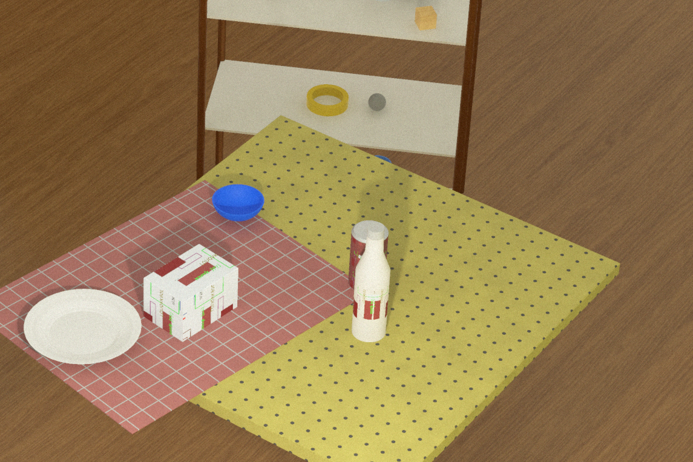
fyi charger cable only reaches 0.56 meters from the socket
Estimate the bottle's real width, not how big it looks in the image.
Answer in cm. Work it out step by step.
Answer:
Depth ≈ 435.4 cm
Edges: (354, 280), (389, 283)
Apparent span = √((389 - 354)² + (283 - 280)²) = 35 px
Focal length ≈ 2530 px
Real span = depth · apparent span / focal length = 435.4 · 35 / 2530 = 6.0 cm
